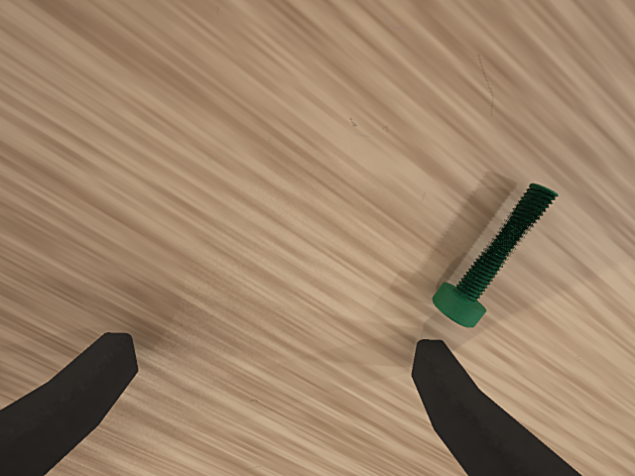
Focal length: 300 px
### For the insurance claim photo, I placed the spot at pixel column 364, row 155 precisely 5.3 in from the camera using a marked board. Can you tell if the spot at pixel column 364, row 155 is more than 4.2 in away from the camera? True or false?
True

